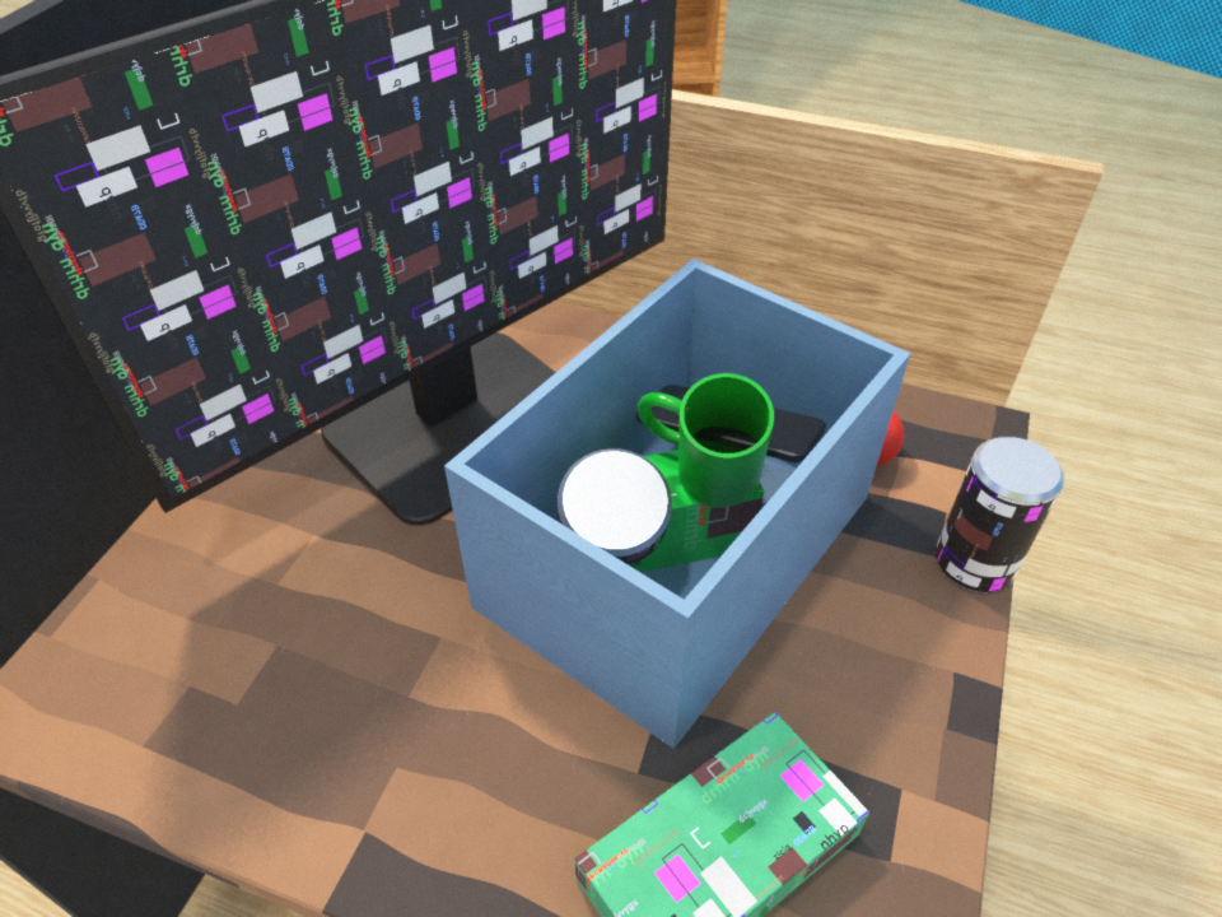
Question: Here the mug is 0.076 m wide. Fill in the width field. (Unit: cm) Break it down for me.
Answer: True size ≈ 7.6 cm, as given
No estimate is needed, so the answer is 7.6 cm.
